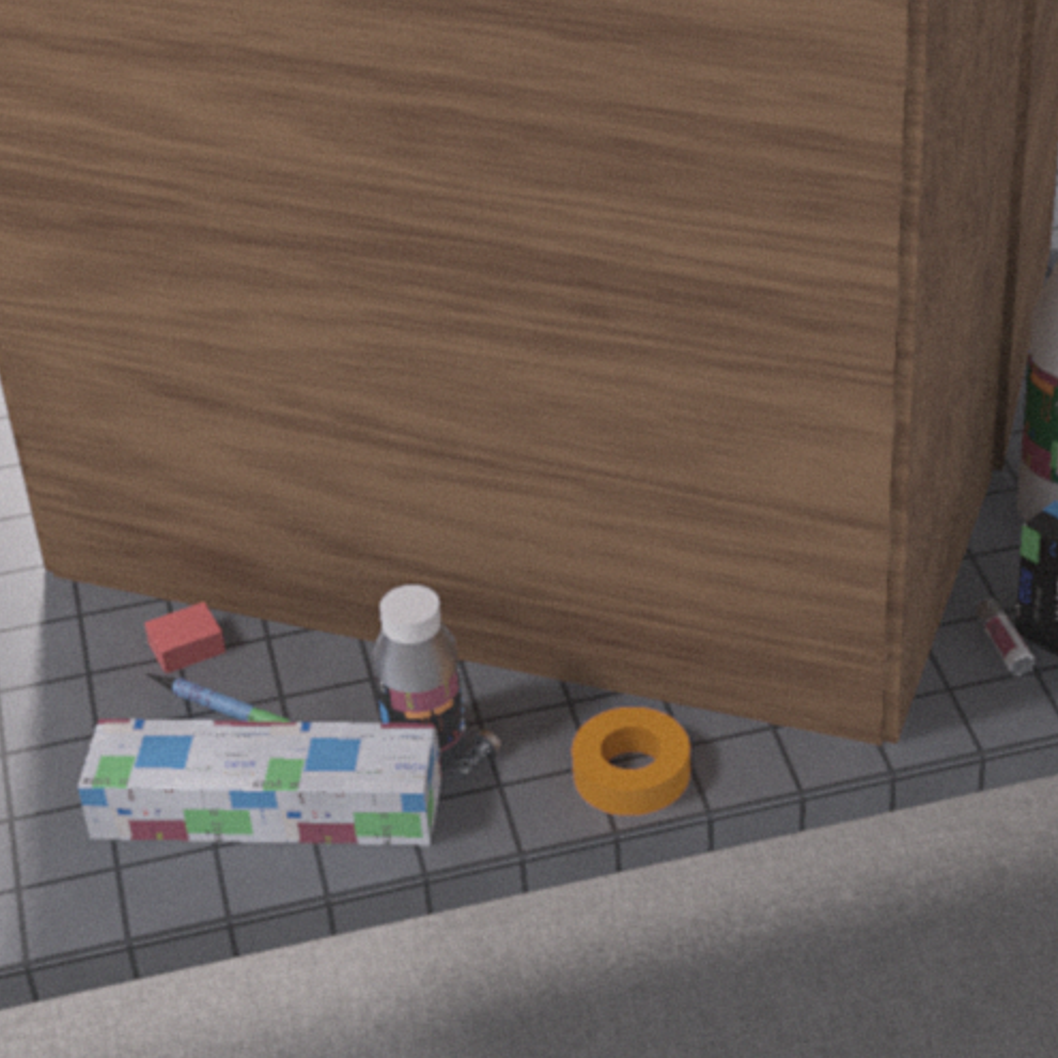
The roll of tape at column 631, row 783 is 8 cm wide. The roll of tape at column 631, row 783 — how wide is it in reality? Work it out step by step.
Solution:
True size ≈ 8.0 cm (as stated)
There's nothing to calculate: the width is 8.0 cm.
